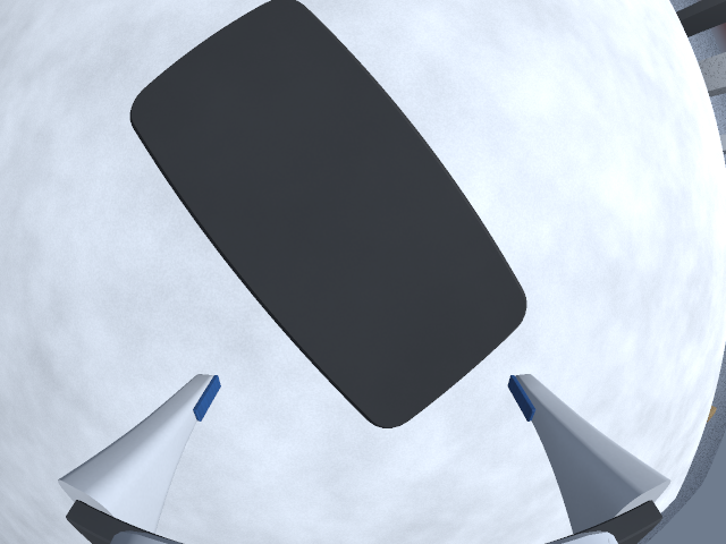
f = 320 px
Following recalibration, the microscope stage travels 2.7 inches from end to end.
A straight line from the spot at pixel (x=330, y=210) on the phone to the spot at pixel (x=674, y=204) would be 8.3 inches long.
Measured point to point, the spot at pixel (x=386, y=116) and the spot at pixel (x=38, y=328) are 6.7 inches apart.
